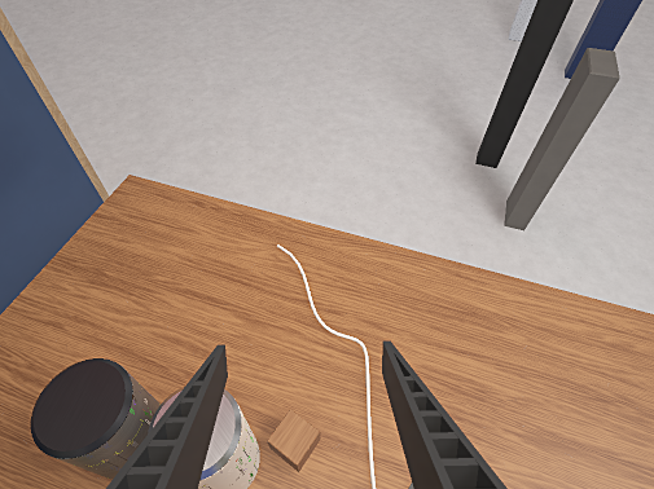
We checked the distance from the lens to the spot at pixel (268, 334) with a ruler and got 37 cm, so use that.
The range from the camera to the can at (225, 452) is 22.1 cm.
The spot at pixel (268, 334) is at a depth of 37 cm.
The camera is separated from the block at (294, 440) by 29.1 cm.
